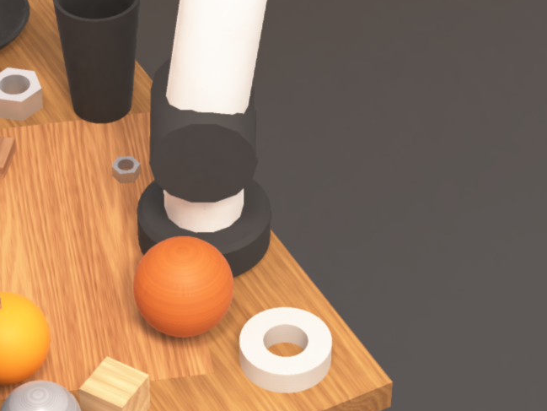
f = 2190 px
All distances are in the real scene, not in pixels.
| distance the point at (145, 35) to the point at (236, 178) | 1.51 metres |
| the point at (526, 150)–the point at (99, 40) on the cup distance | 1.29 metres |
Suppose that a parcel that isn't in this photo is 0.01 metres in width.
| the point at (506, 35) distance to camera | 3.04 metres |
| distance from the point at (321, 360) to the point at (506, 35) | 1.58 metres |
